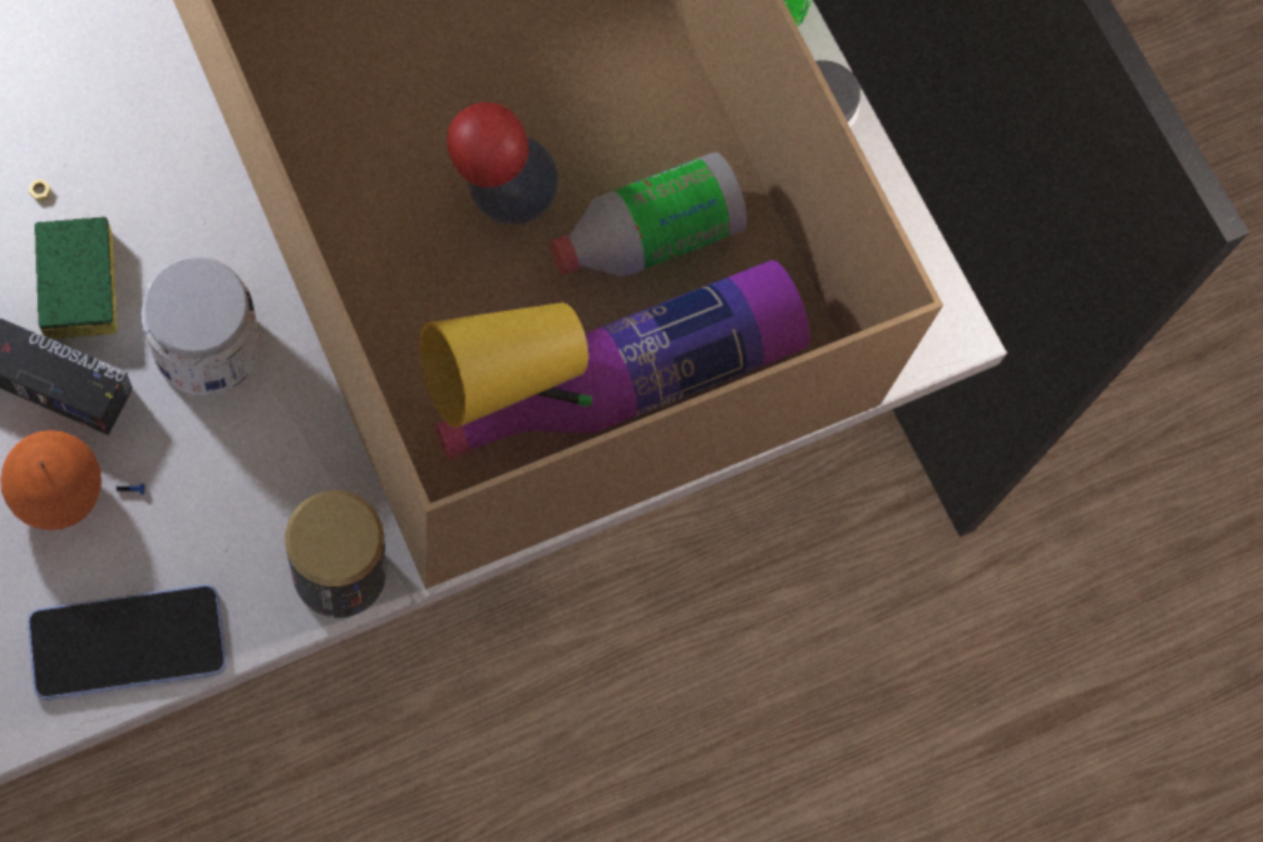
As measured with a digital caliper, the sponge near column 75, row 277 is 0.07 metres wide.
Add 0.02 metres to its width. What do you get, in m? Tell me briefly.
That would be 0.09 metres.
